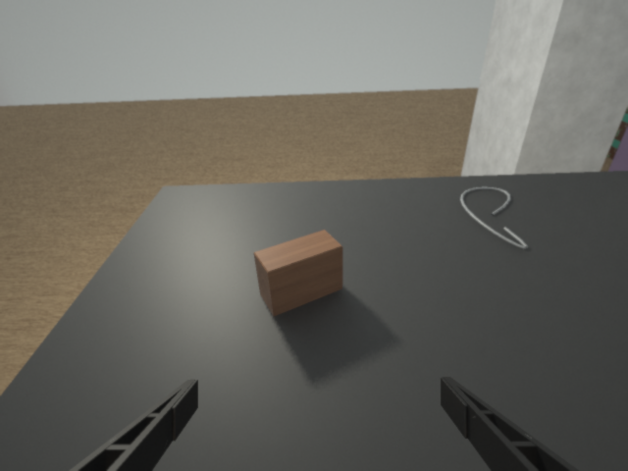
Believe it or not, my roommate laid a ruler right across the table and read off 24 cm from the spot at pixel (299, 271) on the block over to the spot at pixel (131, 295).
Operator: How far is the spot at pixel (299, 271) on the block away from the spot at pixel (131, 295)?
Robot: 24 cm
